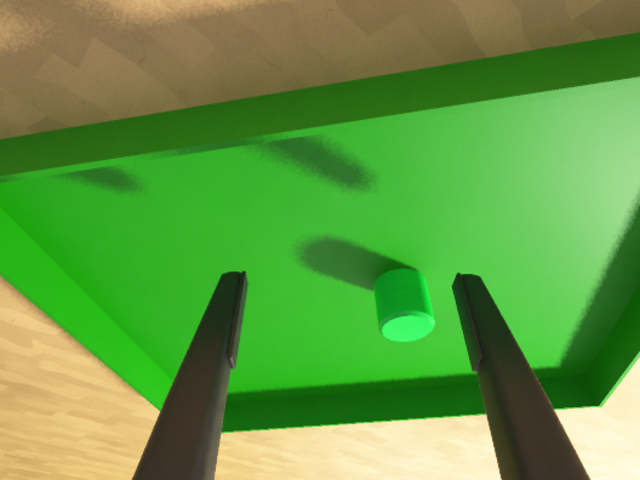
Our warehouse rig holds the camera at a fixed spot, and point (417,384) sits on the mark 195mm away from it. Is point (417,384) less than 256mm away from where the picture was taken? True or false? true
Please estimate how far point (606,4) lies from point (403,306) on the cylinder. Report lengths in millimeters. about 82mm
